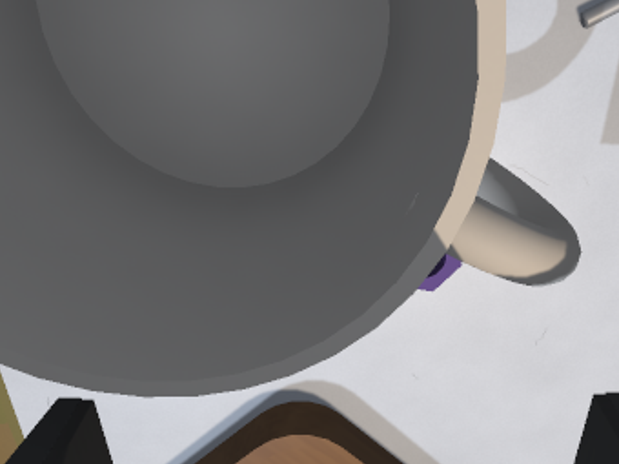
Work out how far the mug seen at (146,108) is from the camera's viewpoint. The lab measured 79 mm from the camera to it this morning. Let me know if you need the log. 79 mm.
